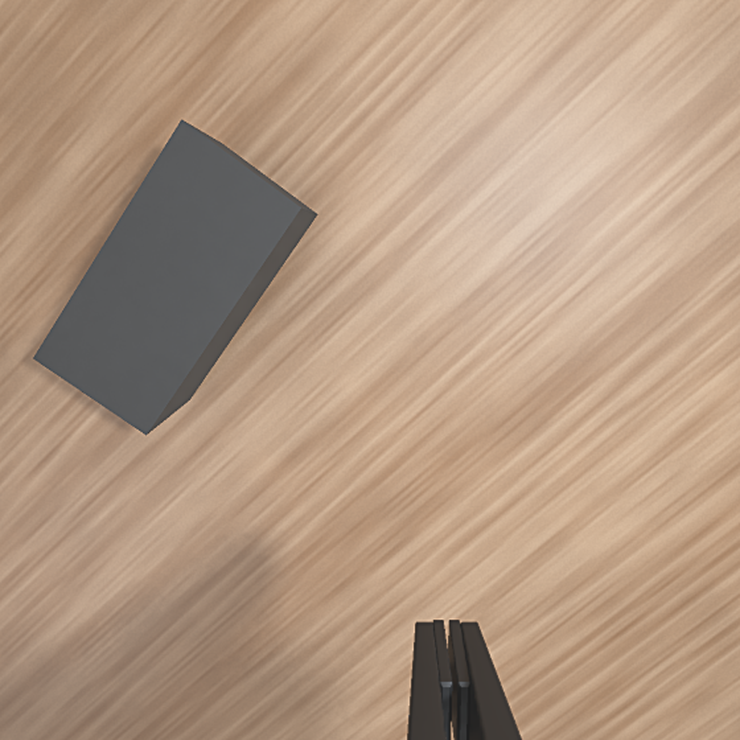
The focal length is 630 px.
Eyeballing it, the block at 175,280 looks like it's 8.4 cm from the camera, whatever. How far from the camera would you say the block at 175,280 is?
18.6 cm
